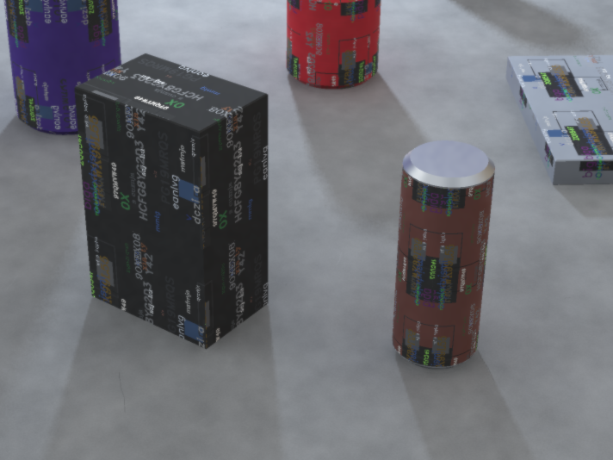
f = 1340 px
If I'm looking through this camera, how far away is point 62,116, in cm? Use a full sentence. Seen from the camera, point 62,116 lies at a depth of 106.2 centimeters.
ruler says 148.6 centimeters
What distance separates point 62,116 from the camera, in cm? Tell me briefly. Point 62,116 sits 148.6 centimeters from the camera.
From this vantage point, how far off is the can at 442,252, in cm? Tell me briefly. The camera depth at the can at 442,252 is 107.7 centimeters.
